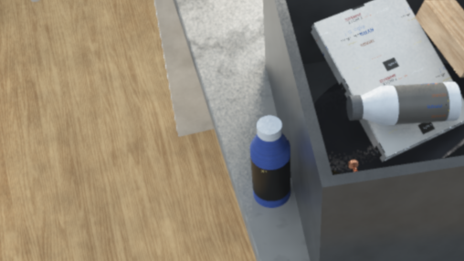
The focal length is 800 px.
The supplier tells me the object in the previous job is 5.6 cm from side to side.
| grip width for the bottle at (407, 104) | 4.6 cm |
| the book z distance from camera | 101.5 cm |
